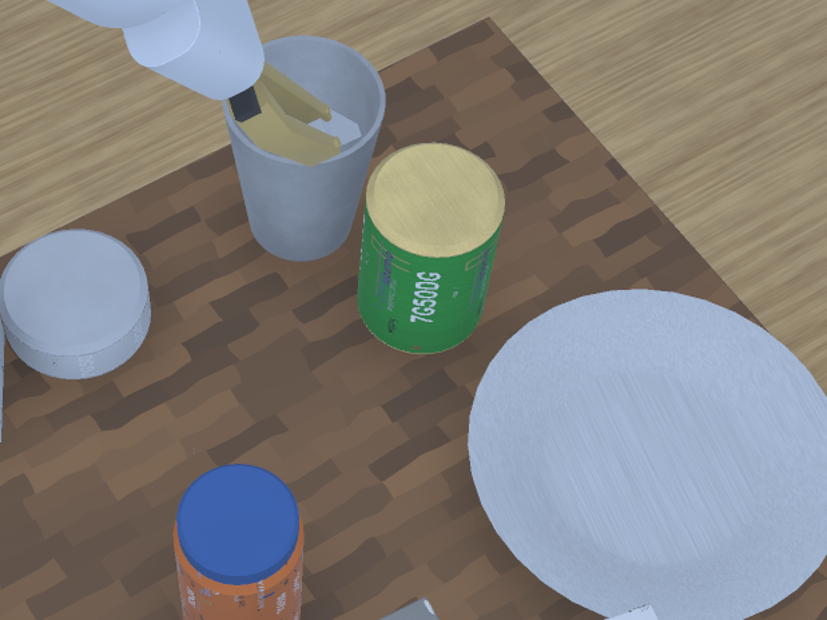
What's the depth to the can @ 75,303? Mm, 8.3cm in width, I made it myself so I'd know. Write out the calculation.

Actual size = 8.3 cm (given)
Edge pixels: (1, 316), (148, 292)
Size in the image = √((148 - 1)² + (316 - 292)²) = 149 px
Focal length ≈ 1630 px
Depth = focal length × actual size / size in the image = 1630 × 8.3 / 149 = 90.8 cm
